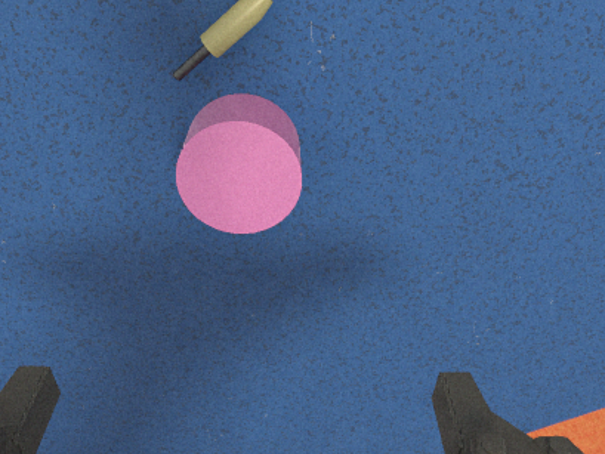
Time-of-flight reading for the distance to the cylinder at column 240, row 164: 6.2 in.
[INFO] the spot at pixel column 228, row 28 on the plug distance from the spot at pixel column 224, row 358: 5.7 in
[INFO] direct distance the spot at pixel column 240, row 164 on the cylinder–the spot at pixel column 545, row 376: 7.3 in
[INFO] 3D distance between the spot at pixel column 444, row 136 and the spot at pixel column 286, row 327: 4.1 in
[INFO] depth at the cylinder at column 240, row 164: 6.2 in
